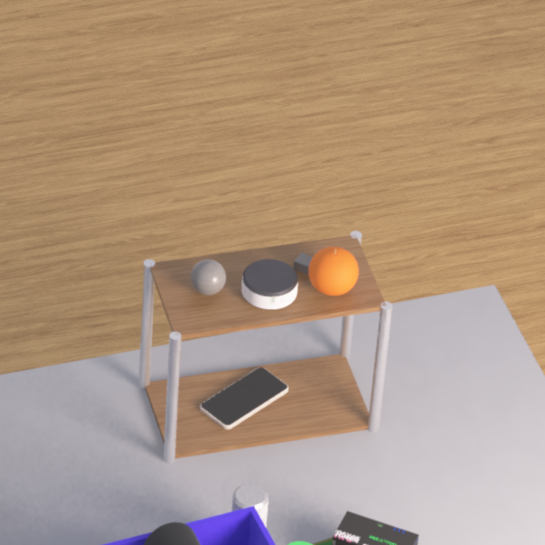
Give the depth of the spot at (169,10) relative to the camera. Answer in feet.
Roughly 23.5 ft.
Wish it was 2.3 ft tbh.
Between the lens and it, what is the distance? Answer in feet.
Approximately 23.5 ft.
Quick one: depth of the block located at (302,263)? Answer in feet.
Roughly 16.8 ft.
